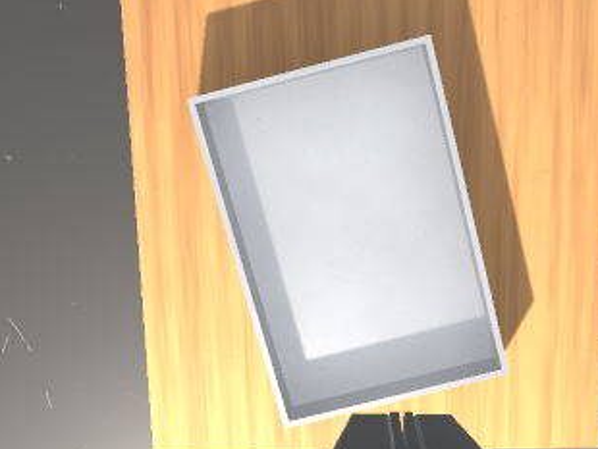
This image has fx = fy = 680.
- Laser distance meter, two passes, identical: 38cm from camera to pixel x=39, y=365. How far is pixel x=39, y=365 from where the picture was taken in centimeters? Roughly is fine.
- 38cm
